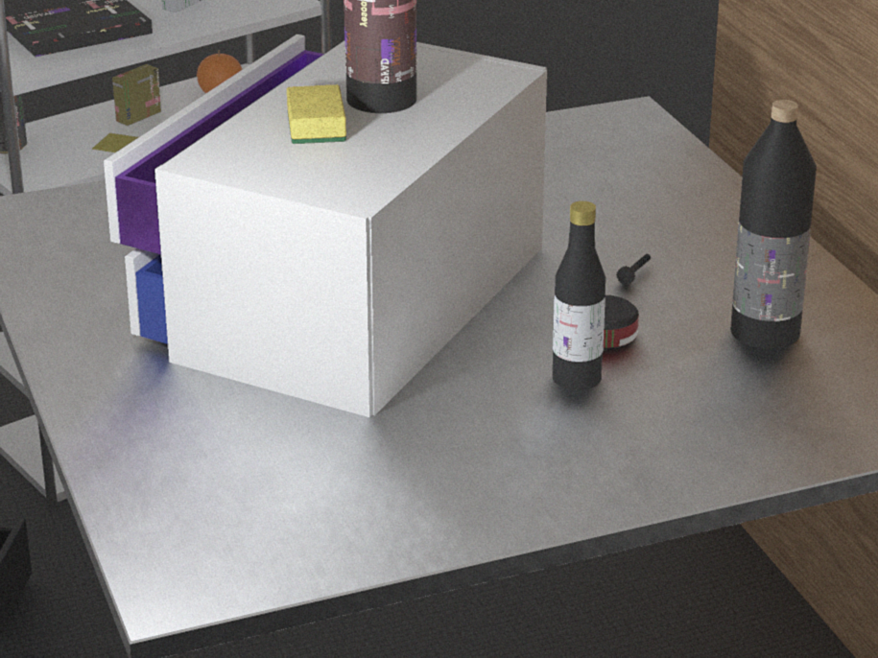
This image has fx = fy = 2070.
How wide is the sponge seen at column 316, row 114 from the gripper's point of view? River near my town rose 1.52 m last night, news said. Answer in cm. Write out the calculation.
Distance ≈ 247.1 cm
Opposite edges: (288, 115), (344, 112)
Size in pixels = sqrt((344 - 288)^2 + (115 - 112)^2) = 56 px
Actual size = distance * size in pixels / focal length = 247.1 * 56 / 2070 = 6.7 cm
